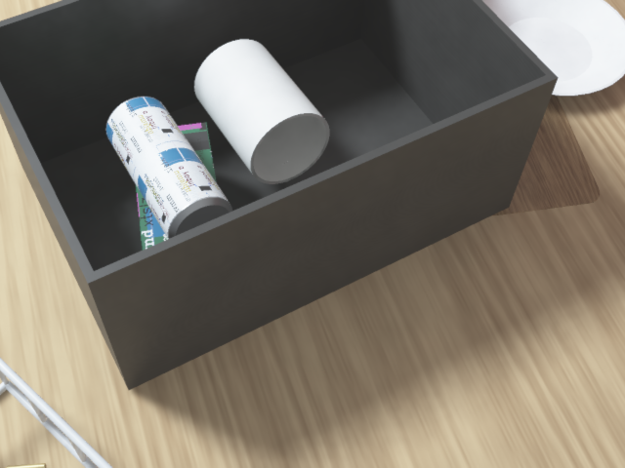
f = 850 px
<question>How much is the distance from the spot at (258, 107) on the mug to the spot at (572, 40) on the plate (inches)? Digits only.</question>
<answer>15.8</answer>
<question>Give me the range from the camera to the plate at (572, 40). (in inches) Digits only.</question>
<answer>35.8</answer>
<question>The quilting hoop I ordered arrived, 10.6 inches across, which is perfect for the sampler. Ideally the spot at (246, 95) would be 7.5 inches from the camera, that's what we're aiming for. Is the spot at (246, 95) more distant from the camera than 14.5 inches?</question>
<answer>yes</answer>
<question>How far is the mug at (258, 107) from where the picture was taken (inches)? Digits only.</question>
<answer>27.4</answer>
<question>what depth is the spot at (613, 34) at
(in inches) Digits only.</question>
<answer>35.4</answer>
